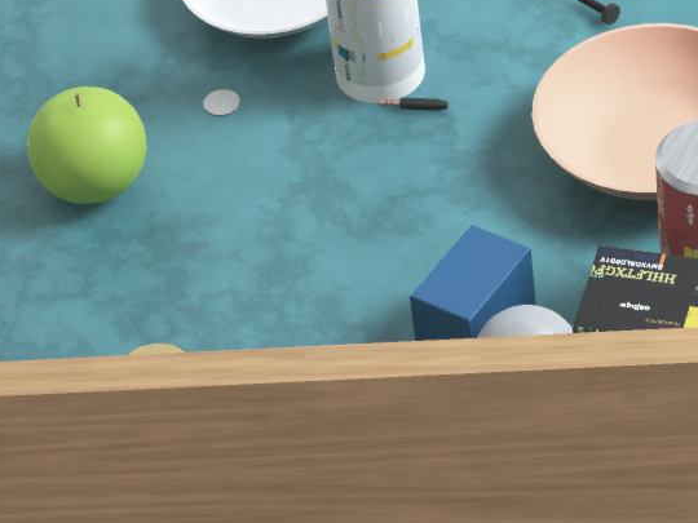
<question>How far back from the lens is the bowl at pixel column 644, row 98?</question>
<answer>About 266 cm</answer>
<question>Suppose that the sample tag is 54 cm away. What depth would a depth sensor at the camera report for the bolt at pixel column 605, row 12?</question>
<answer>About 271 cm</answer>
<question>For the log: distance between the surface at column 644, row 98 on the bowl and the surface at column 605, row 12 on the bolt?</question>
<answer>About 8 cm</answer>
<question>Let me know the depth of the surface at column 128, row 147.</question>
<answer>About 261 cm</answer>
